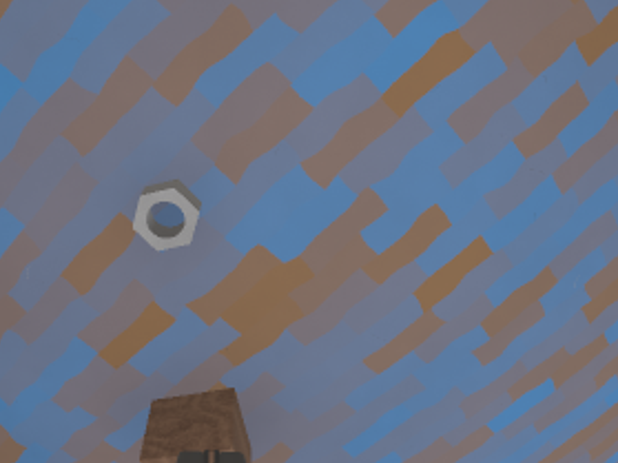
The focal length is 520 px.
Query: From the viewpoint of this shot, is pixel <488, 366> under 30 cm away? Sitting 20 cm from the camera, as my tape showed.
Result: Yes
